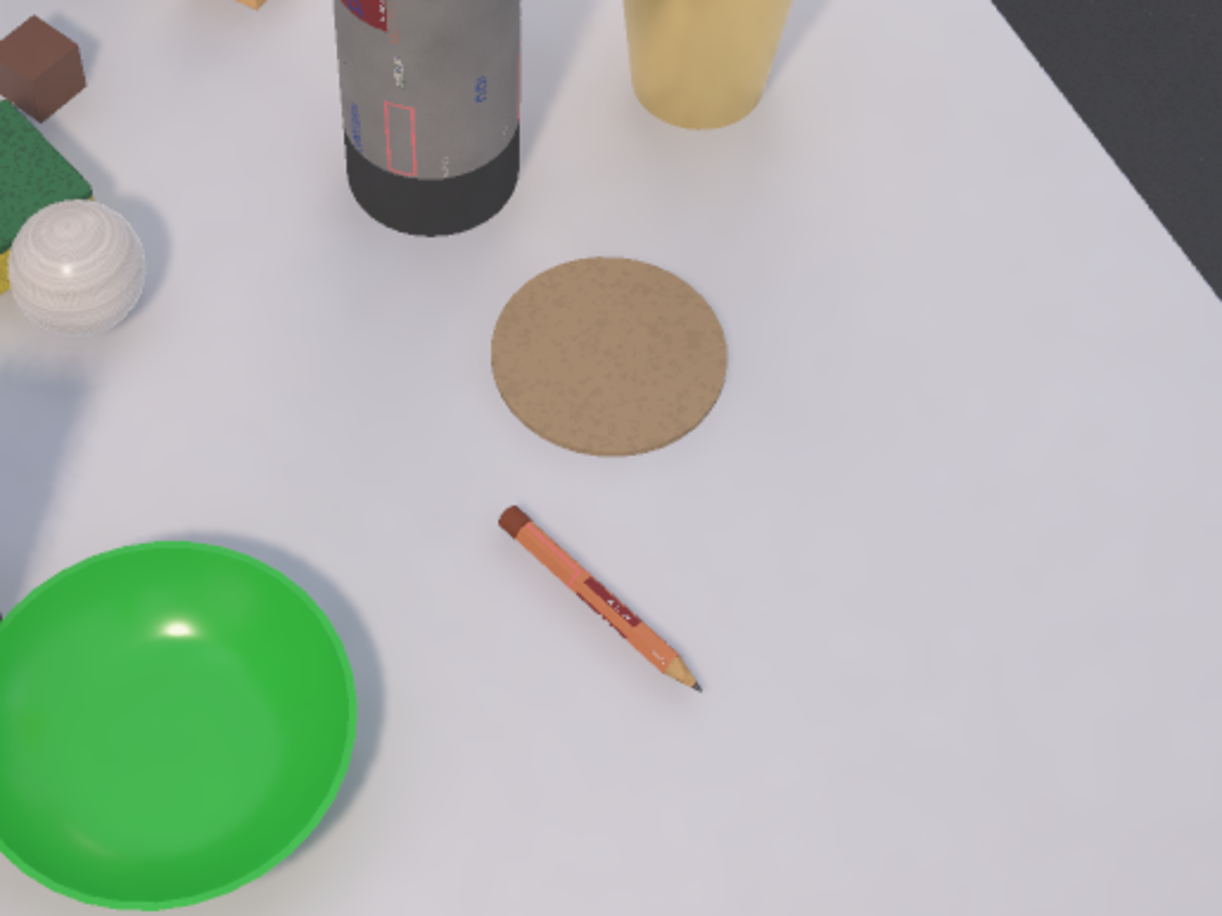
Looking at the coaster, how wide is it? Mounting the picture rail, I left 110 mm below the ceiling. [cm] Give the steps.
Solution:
Depth ≈ 98.4 cm
Endpoints: (492, 357), (727, 357)
Apparent size = 727 − 492 = 235 px
Focal length ≈ 2390 px
Actual size = depth × apparent size / focal length = 98.4 × 235 / 2390 = 9.7 cm
